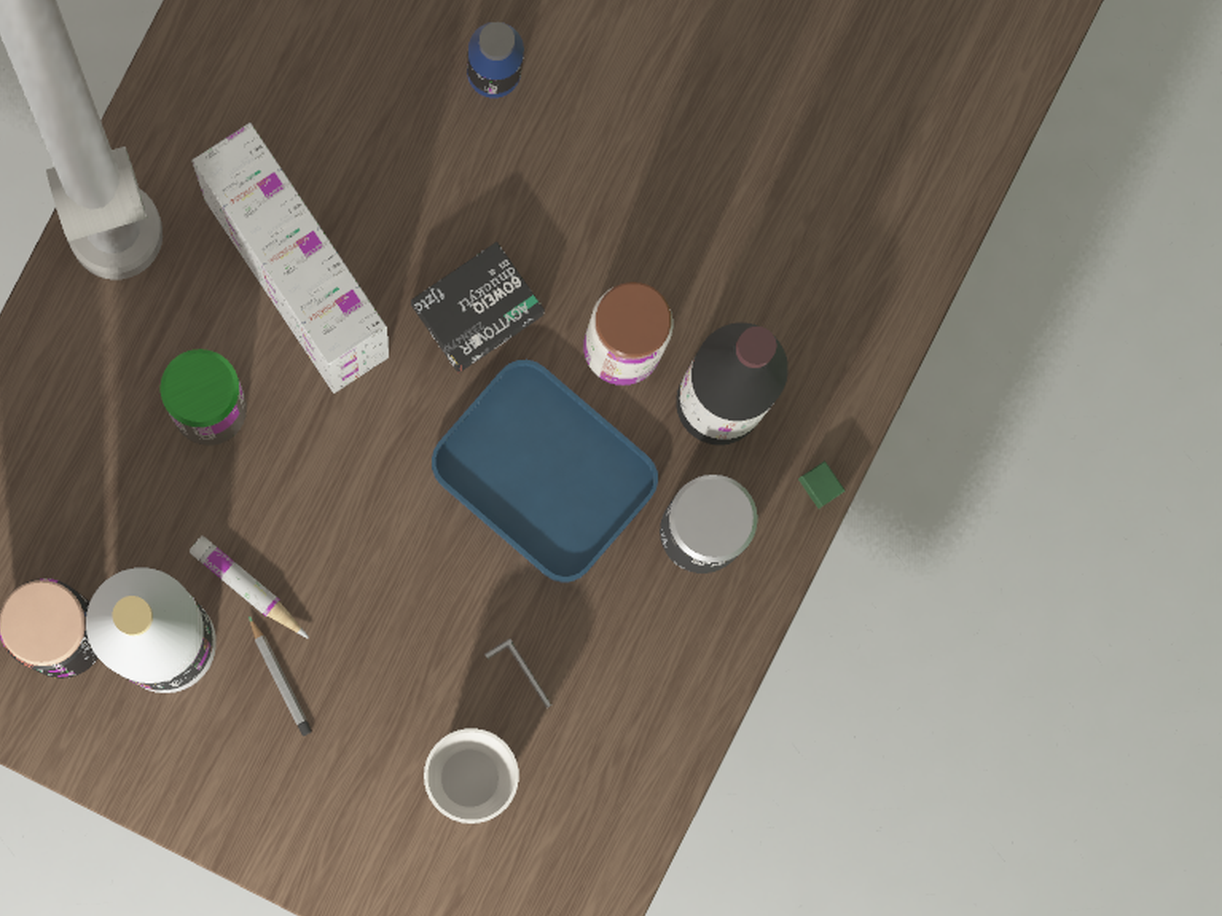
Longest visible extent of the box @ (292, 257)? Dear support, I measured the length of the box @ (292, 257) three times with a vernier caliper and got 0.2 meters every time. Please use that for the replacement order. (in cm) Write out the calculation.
Real size = 20.0 cm (from the question)
Answer: 20.0 cm
